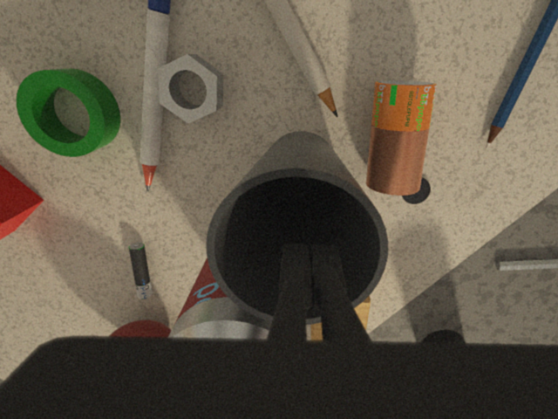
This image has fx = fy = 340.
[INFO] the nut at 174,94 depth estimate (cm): 20.4
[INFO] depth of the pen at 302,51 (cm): 18.8
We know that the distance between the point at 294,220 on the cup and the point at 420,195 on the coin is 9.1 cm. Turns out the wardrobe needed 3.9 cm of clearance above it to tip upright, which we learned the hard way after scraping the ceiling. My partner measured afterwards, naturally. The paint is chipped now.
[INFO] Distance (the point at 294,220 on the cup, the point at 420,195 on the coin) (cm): 9.1
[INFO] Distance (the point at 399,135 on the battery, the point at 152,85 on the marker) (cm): 14.3
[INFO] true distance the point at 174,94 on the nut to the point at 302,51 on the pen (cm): 7.8
